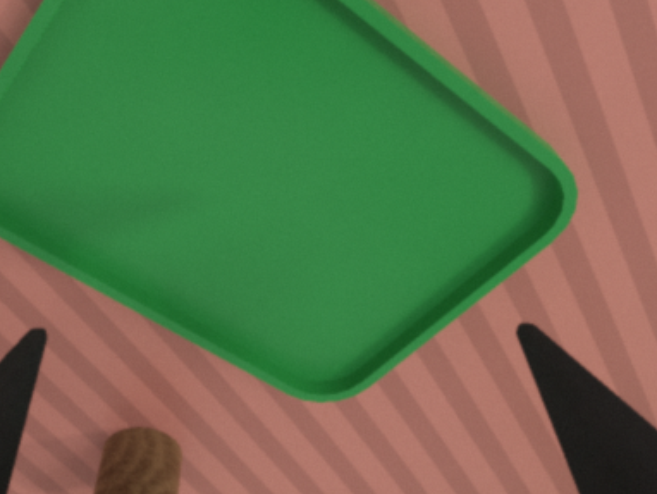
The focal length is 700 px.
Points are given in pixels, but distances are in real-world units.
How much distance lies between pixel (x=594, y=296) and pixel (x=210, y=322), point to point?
14.4 cm
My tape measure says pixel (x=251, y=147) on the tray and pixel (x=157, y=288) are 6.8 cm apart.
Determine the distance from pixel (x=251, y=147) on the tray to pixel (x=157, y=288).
6.8 cm
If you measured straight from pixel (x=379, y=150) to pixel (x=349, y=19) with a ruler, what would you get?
4.5 cm
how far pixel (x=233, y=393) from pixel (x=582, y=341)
13.9 cm
